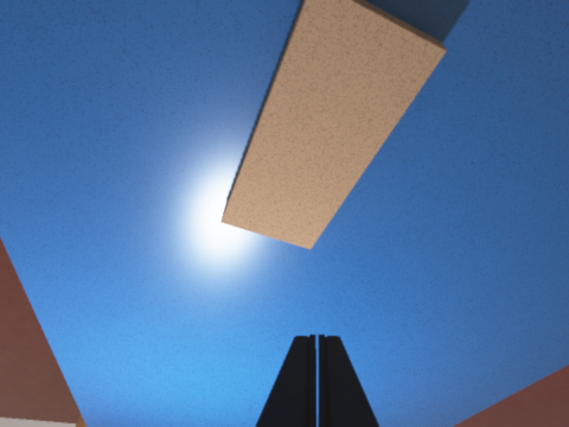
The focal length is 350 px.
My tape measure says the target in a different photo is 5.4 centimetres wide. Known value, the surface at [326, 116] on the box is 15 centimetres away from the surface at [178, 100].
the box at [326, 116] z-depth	33.7 centimetres
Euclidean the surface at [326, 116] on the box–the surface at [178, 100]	15 centimetres
